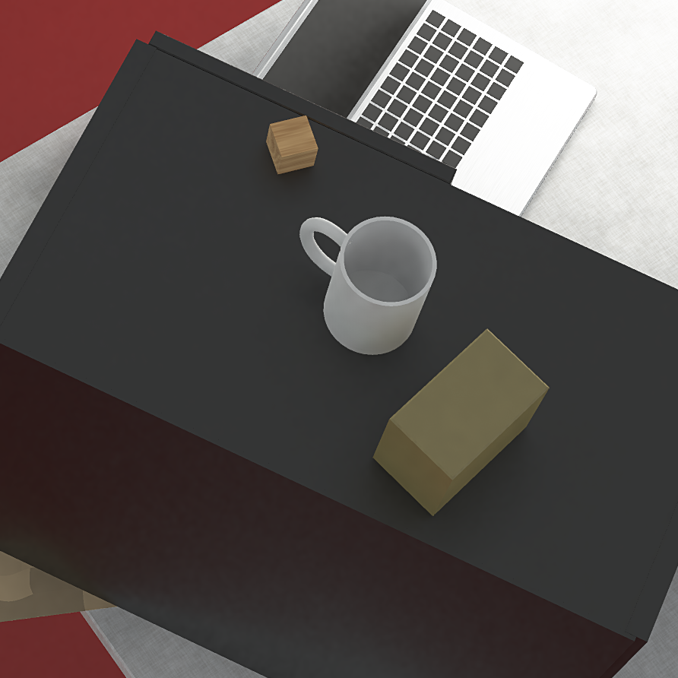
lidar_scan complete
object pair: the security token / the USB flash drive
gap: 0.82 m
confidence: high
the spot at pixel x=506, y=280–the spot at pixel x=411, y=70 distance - 0.68 m
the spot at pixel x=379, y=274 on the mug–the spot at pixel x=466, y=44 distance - 0.73 m
